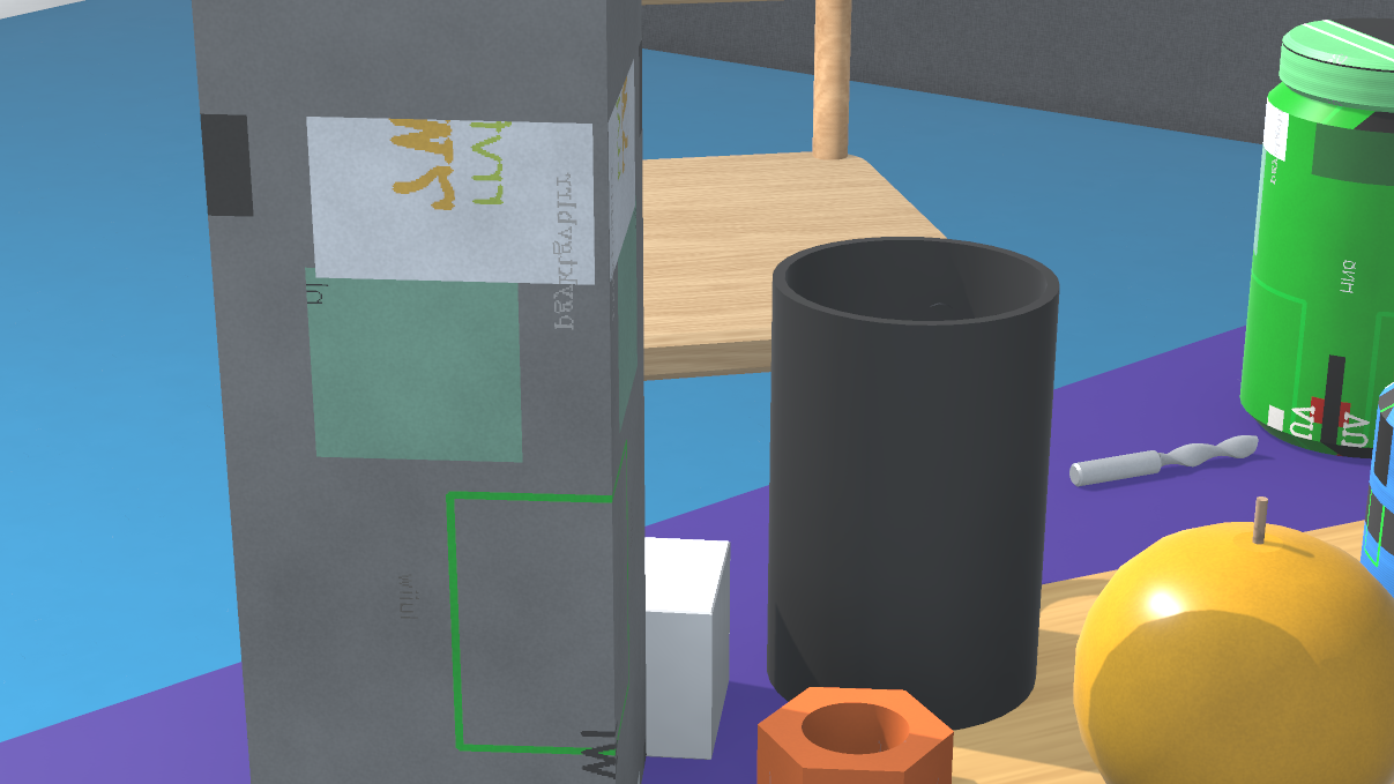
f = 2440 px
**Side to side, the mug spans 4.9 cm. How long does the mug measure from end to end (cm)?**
8.4

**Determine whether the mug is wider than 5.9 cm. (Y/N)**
N

